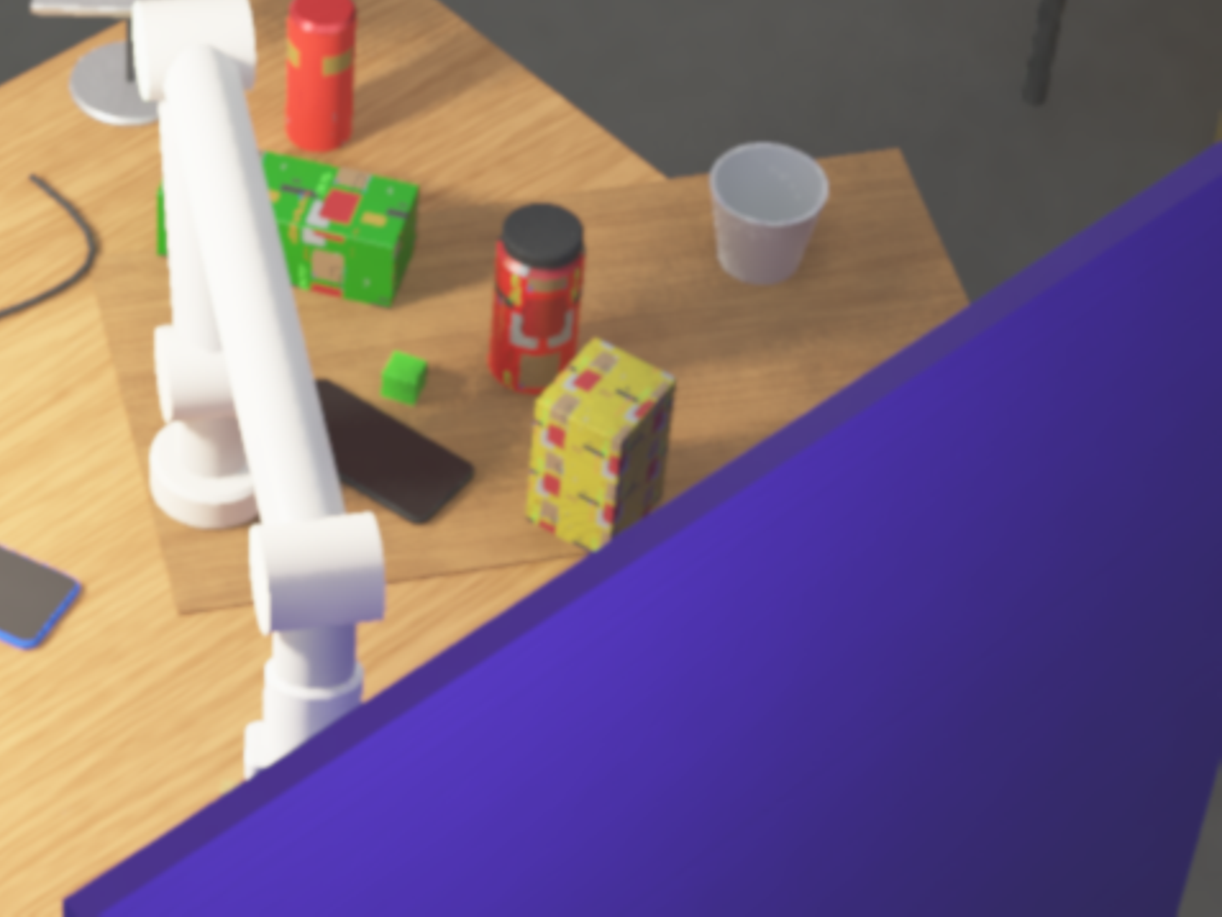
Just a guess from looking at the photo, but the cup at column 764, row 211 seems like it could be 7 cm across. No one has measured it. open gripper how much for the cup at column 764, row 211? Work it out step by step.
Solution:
Depth ≈ 327.5 cm
Opposite edges: (716, 213), (818, 213)
Size in pixels = 818 − 716 = 102 px
Focal length ≈ 4310 px
Physical size = depth × size in pixels ÷ focal length = 327.5 × 102 ÷ 4310 = 7.8 cm
